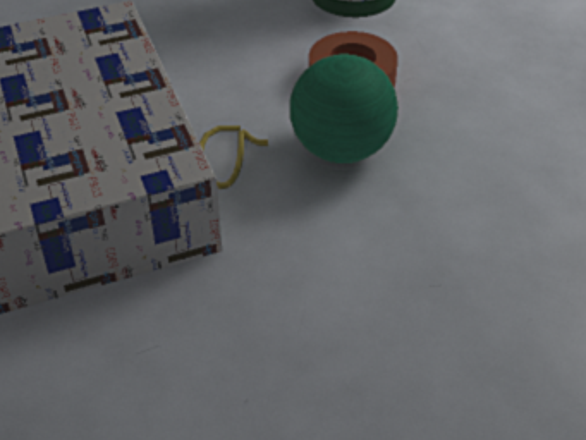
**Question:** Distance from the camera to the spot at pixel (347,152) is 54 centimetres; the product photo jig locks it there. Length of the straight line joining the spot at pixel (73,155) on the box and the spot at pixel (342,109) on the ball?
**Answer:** Straight line: 15.4 centimetres.

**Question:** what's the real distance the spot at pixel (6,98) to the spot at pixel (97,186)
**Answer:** Straight line: 9.9 centimetres.

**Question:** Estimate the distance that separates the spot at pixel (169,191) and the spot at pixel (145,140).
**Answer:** It comes to 4.3 centimetres.

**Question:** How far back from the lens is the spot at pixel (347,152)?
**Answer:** That's given as 54 centimetres.

